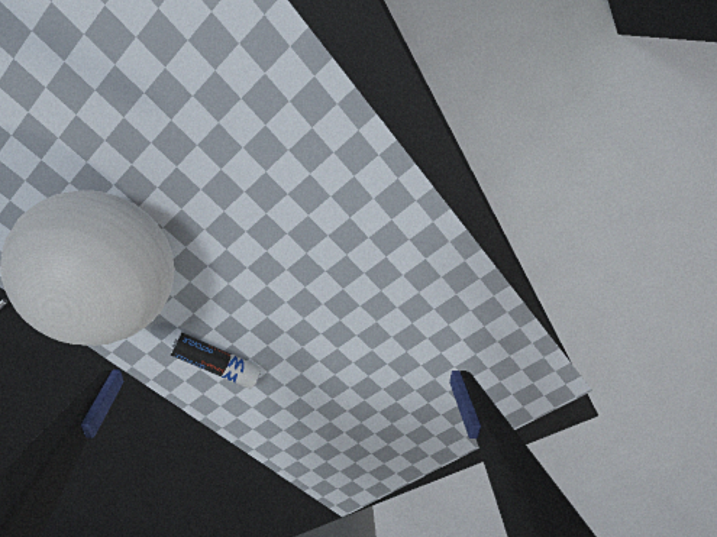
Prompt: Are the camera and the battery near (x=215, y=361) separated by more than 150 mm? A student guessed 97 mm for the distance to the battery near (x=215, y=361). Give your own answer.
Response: Yes

